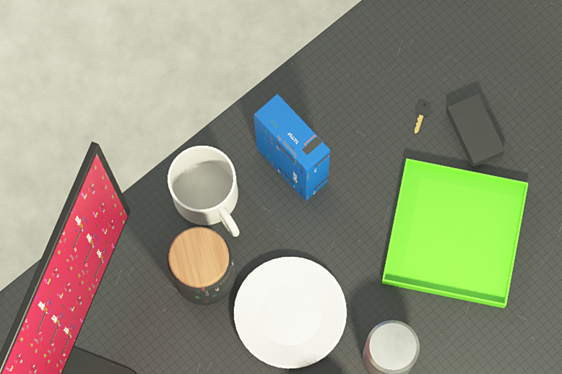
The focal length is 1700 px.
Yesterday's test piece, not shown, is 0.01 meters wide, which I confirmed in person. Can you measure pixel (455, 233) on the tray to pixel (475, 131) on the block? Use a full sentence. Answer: Measured point to point, pixel (455, 233) on the tray and pixel (475, 131) on the block are 0.14 meters apart.
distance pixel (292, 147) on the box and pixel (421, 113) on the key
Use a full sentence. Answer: Measured point to point, pixel (292, 147) on the box and pixel (421, 113) on the key are 0.26 meters apart.
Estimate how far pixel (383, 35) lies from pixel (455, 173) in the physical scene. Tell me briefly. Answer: The Euclidean distance from pixel (455, 173) to pixel (383, 35) measures 0.22 meters.
